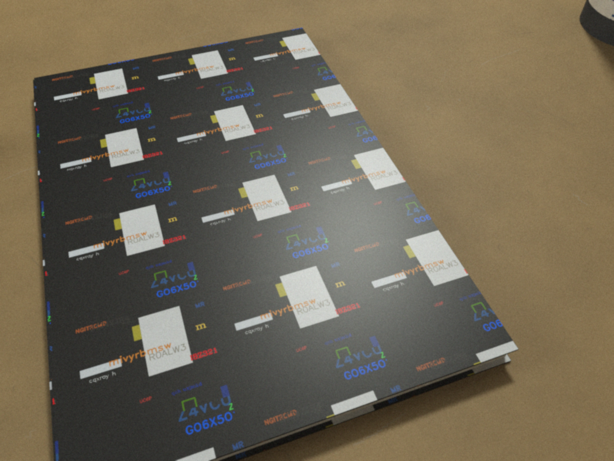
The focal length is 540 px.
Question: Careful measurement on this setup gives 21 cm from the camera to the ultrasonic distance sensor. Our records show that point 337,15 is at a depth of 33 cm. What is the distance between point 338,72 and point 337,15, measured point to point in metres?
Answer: 0.06 meters

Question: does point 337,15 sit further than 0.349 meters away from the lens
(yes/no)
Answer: No

